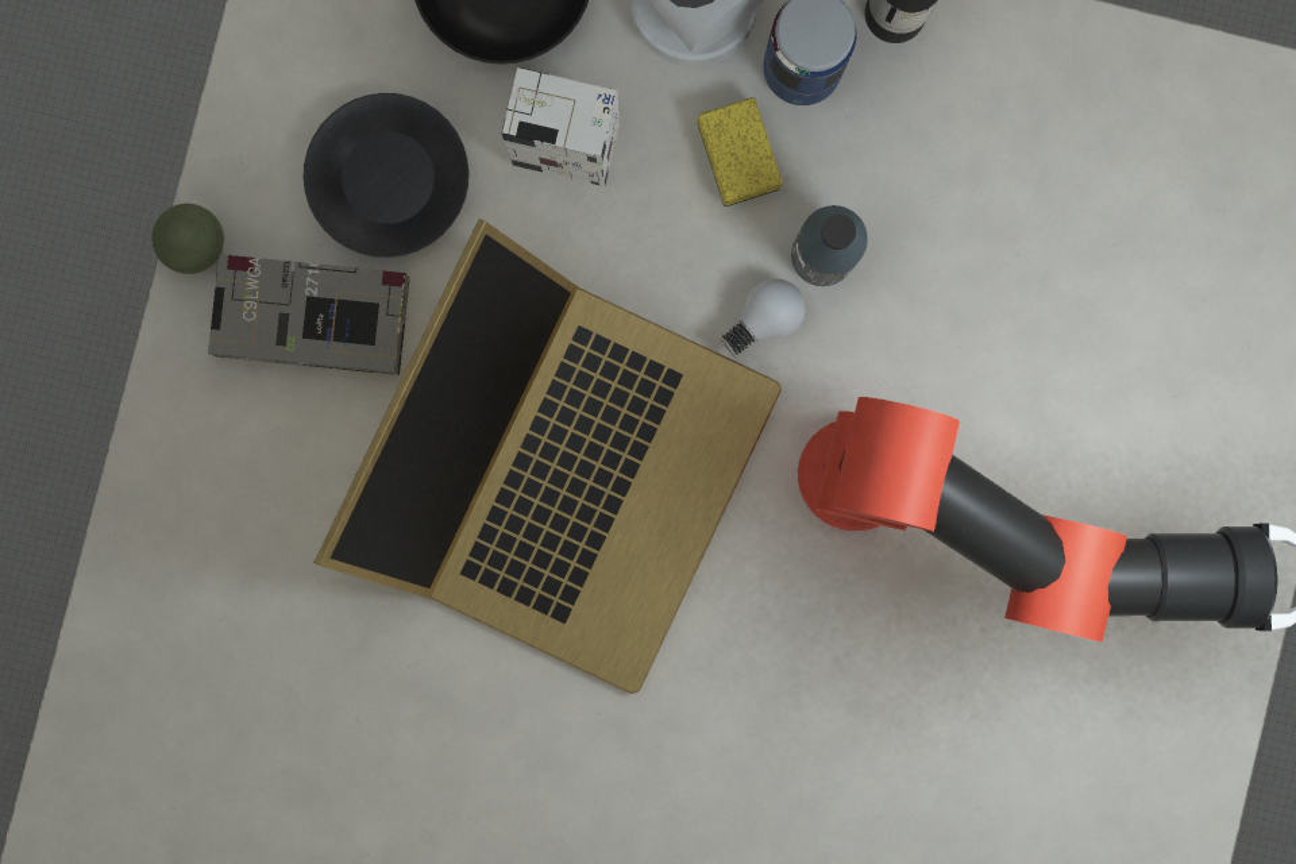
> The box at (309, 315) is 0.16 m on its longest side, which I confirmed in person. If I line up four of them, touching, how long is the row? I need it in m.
0.64
